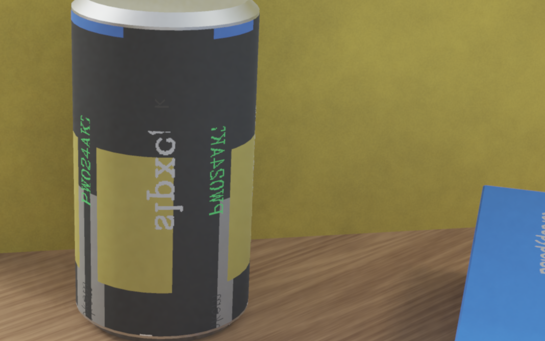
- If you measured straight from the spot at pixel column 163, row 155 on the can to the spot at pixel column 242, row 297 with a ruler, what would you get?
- 7 cm
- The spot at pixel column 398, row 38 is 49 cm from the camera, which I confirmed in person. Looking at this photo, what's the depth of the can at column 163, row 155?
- 39 cm
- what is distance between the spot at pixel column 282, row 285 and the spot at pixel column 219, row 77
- 11 cm
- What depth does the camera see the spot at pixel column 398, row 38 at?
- 49 cm
